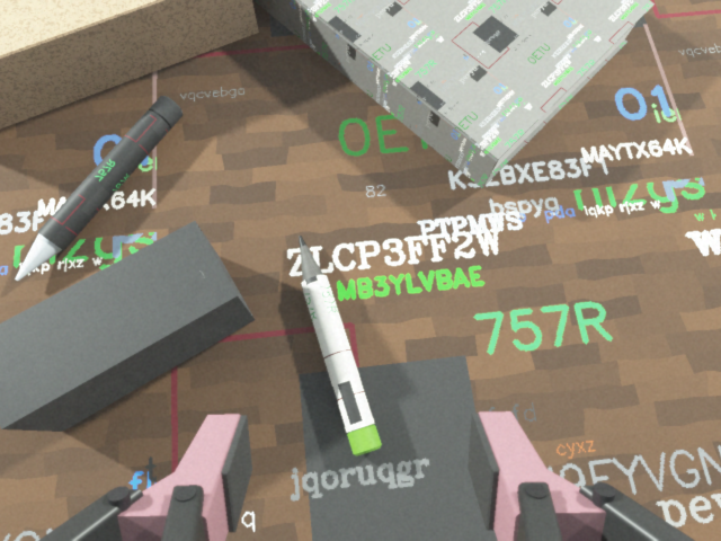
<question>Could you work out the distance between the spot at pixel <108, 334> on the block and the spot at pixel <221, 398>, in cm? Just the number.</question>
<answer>5.8</answer>
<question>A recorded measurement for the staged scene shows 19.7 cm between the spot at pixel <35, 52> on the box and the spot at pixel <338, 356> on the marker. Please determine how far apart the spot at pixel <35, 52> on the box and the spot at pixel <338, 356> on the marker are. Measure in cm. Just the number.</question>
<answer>19.7</answer>
